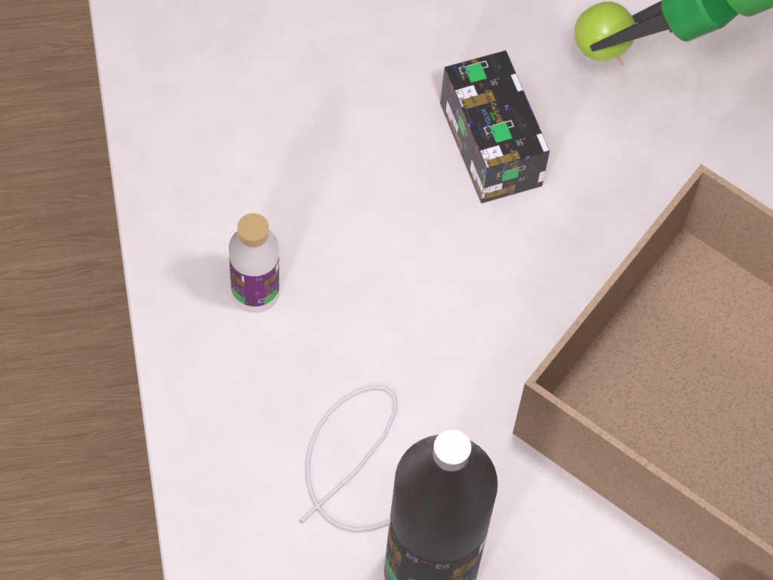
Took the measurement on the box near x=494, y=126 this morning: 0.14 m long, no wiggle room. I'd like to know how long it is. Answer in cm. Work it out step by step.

Real span = 14.0 cm (given)
Answer: 14.0 cm
